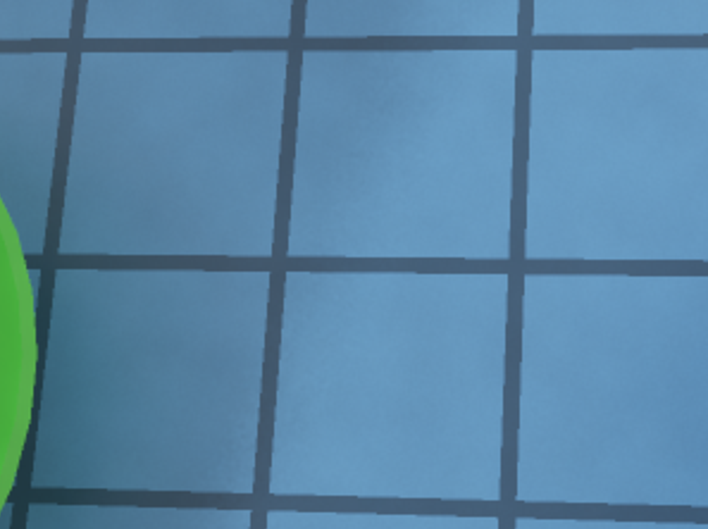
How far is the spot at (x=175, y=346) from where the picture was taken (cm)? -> 28 centimetres
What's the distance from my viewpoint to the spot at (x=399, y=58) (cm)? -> 29 centimetres
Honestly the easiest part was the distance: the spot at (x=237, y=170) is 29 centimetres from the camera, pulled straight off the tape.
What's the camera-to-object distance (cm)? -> 29 centimetres
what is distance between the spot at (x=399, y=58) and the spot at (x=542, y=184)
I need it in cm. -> 5 centimetres
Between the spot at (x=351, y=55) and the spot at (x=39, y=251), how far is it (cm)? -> 8 centimetres
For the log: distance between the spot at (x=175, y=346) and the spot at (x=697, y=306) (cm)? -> 11 centimetres
